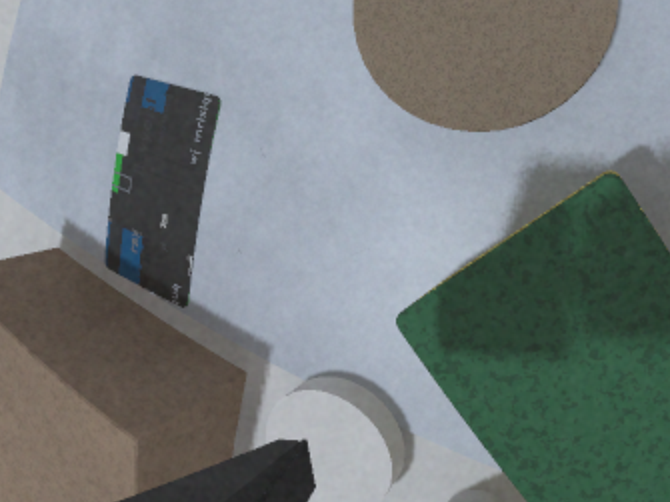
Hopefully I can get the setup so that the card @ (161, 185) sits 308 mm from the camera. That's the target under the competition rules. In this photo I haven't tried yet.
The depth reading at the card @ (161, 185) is 232 mm.
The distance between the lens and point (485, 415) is 148 mm.
